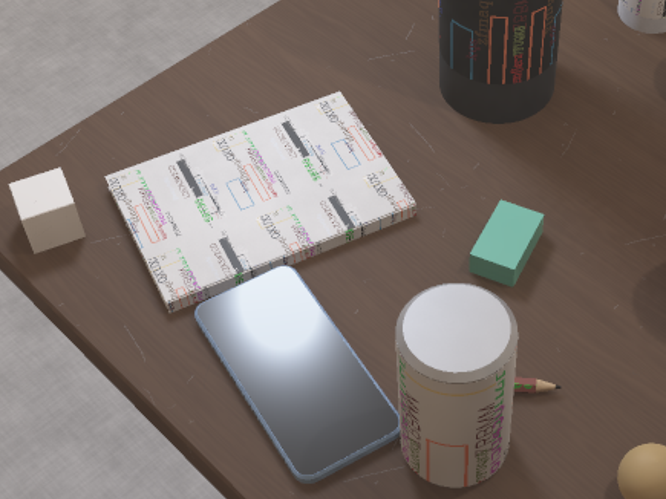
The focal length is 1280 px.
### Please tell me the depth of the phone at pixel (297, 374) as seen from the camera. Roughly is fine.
about 0.8m

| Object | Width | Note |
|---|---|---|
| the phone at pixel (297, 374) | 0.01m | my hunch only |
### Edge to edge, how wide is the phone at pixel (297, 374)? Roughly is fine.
about 0.07m

